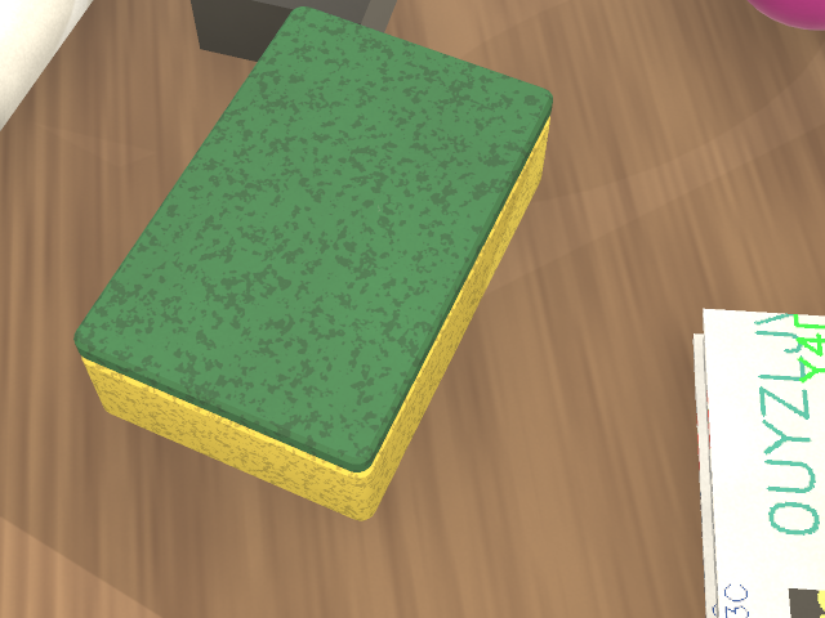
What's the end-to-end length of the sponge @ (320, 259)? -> 0.106 m
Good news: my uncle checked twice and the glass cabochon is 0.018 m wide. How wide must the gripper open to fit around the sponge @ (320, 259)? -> 0.072 m
